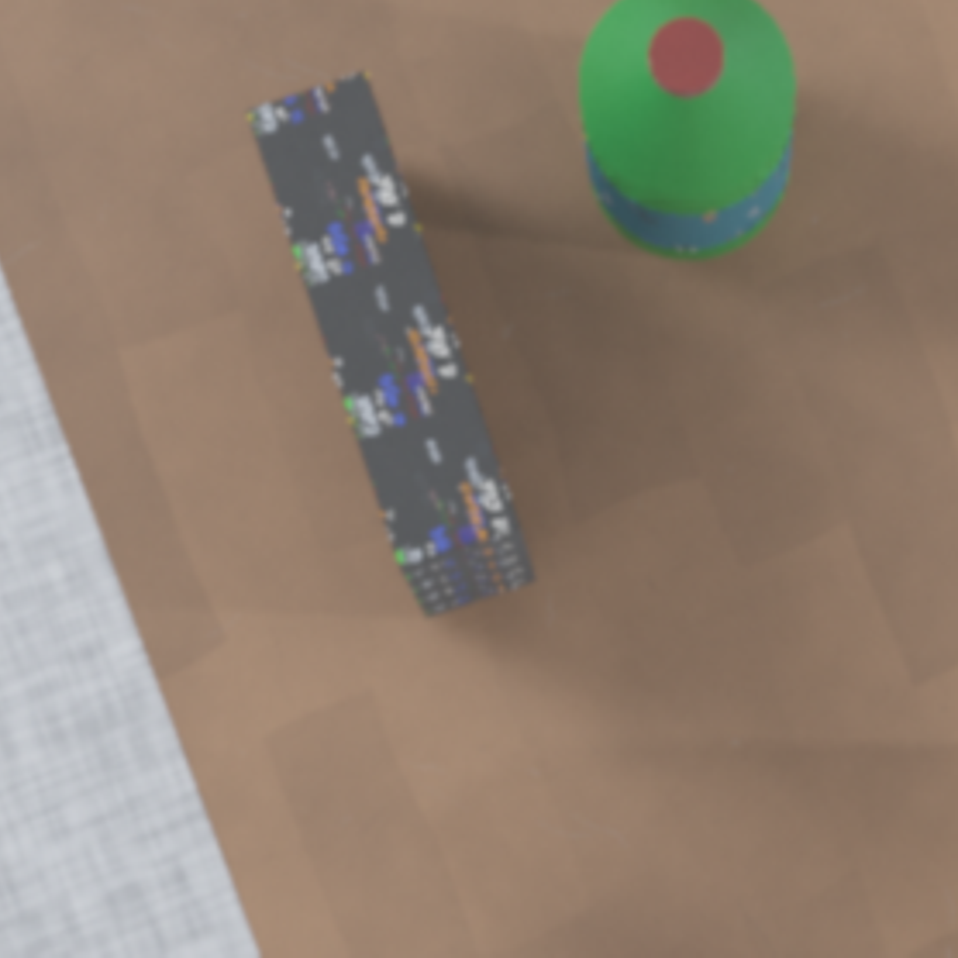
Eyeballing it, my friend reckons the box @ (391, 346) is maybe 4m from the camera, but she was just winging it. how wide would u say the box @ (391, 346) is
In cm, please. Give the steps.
Distance from the camera ~ 290.9 cm
Opposite edges: (331, 366), (449, 326)
Size in the image = sqrt((449 - 331)**2 + (366 - 326)**2) = 125 px
Focal length ~ 7350 px
Real size = distance from the camera * size in the image / focal length = 290.9 * 125 / 7350 = 4.9 cm
